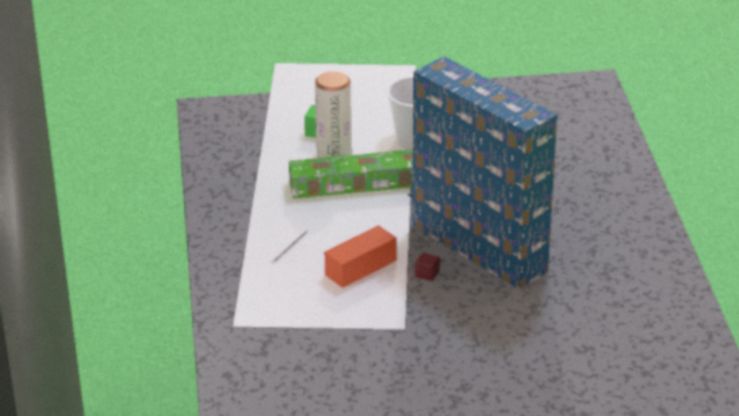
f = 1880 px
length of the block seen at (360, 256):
11 cm
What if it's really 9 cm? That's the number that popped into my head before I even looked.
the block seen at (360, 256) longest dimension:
11 cm
